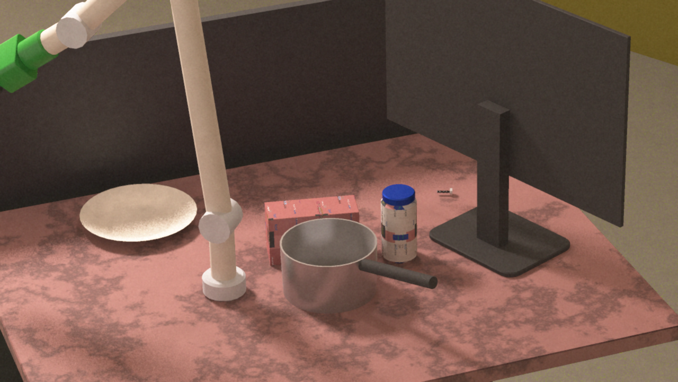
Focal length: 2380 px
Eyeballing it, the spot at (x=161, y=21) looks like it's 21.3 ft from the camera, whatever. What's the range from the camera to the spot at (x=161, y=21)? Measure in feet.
23.6 ft
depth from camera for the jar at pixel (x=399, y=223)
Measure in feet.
13.8 ft
